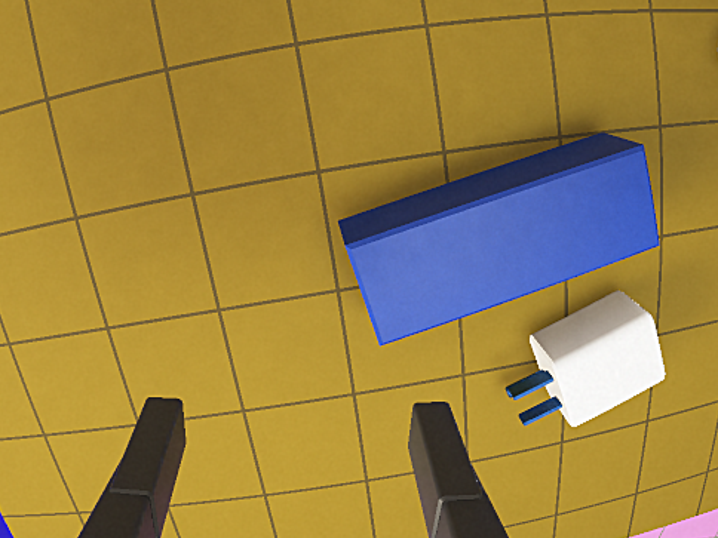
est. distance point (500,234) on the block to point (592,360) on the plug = 61 mm
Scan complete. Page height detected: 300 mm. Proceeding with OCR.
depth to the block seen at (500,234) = 186 mm
